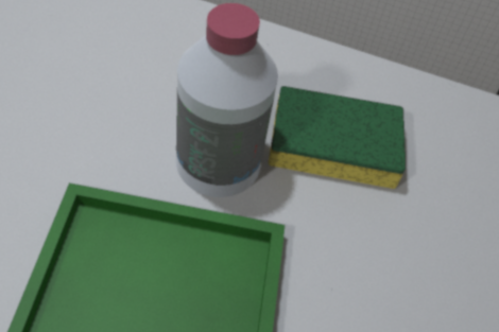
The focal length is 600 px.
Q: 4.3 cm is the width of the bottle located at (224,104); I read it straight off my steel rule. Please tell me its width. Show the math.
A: Physical span = 4.3 cm (as stated)
Answer: 4.3 cm
